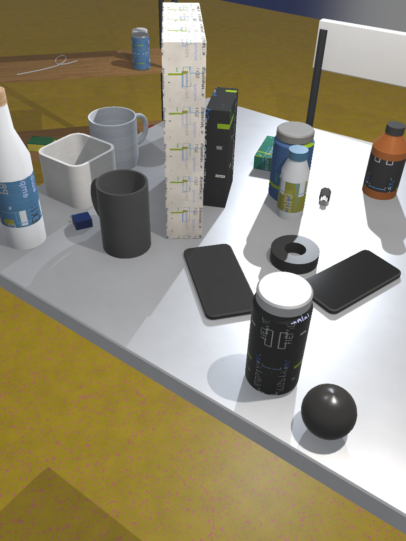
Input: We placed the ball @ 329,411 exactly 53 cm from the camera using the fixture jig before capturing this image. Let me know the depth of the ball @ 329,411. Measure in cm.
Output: 53
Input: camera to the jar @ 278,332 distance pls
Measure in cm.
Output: 53.7
